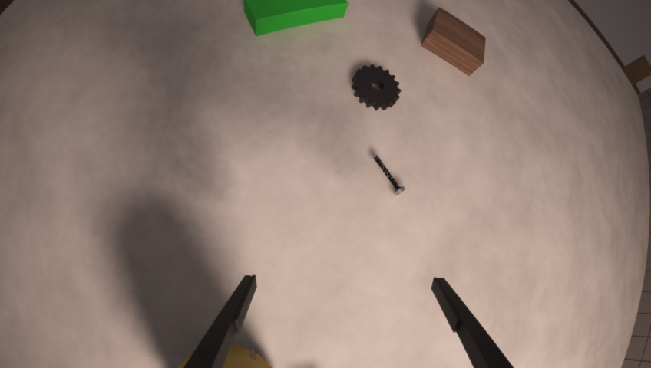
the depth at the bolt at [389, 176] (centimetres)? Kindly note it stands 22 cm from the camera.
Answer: 22 cm
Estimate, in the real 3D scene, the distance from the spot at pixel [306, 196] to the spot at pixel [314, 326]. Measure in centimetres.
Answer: 9.5 cm
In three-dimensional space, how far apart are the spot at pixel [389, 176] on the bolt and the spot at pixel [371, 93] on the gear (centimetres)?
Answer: 7.2 cm
